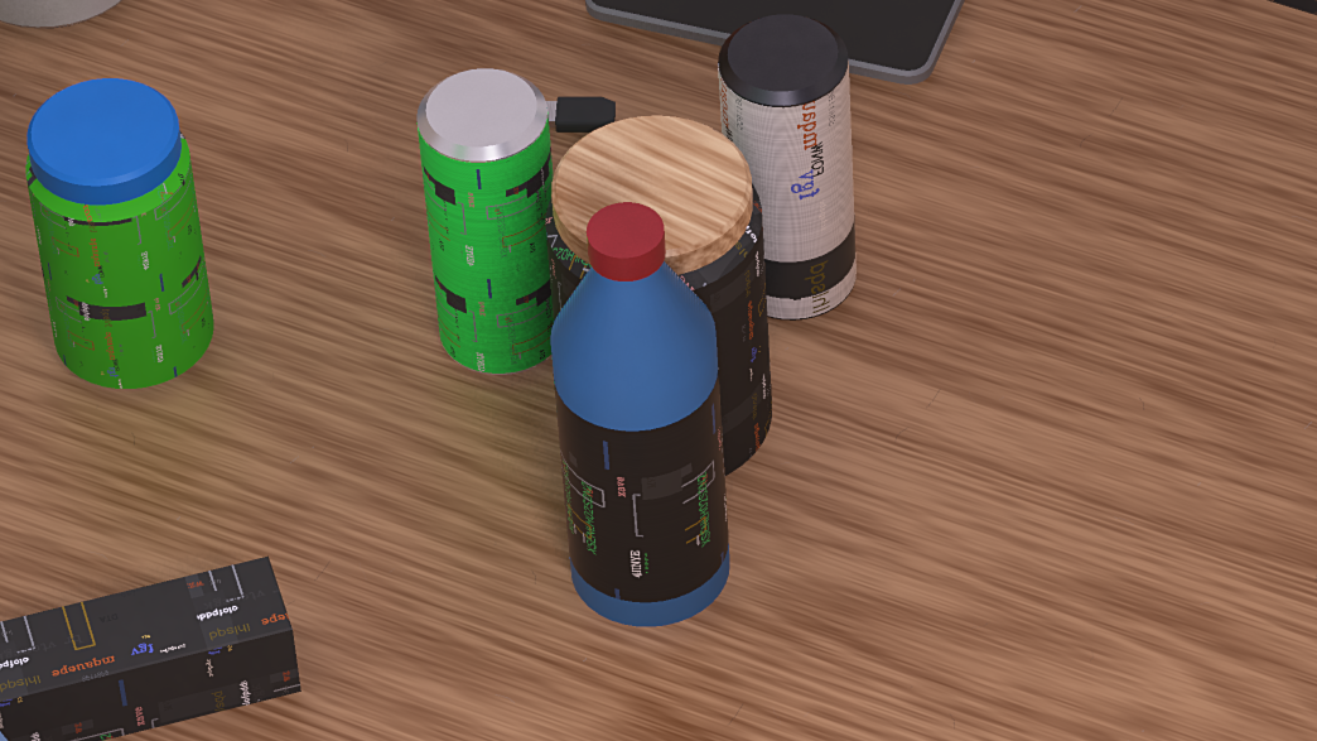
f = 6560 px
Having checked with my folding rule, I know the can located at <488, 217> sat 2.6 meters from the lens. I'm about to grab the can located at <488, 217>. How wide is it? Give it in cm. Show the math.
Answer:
Distance ≈ 260.0 cm, as given
Edges: (429, 228), (546, 216)
Size in the image = √((546 - 429)² + (228 - 216)²) = 118 px
Real size = distance × size in the image / focal length = 260.0 × 118 / 6560 = 4.7 cm
